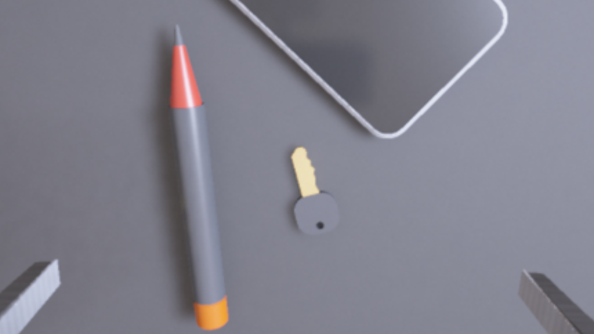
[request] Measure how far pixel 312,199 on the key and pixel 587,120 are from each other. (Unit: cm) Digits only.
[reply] 12.9
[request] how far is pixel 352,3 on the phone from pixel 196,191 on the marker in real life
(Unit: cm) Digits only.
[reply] 10.3
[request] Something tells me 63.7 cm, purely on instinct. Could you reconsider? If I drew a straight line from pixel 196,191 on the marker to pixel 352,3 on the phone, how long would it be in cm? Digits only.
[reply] 10.3
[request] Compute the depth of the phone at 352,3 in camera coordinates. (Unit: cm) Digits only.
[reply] 21.1
